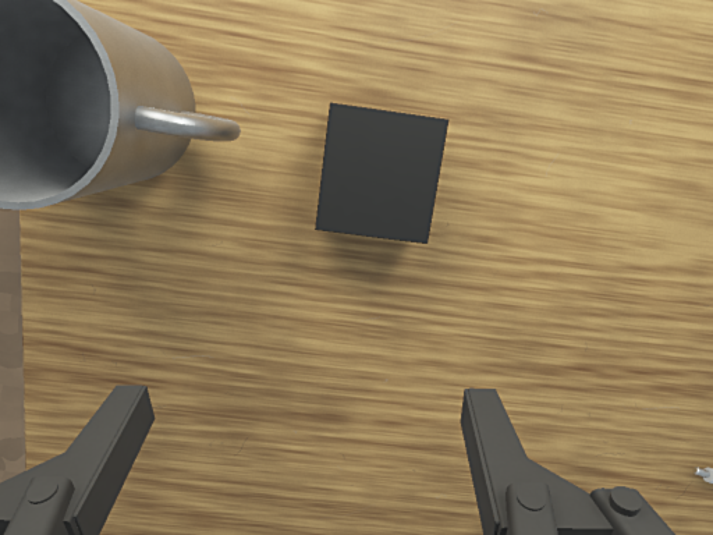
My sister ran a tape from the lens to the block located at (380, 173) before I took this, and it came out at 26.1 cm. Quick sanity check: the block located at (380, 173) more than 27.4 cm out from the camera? No.
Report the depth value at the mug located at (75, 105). ~28.4 cm.
